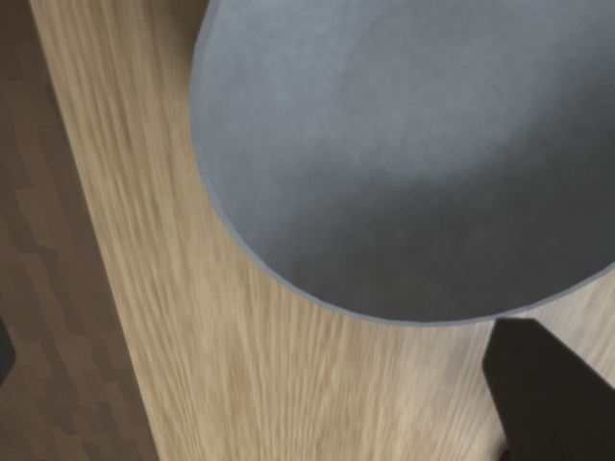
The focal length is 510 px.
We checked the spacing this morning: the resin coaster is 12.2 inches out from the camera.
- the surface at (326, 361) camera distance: 11.8 inches
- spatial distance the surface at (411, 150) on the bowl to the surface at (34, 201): 37 inches
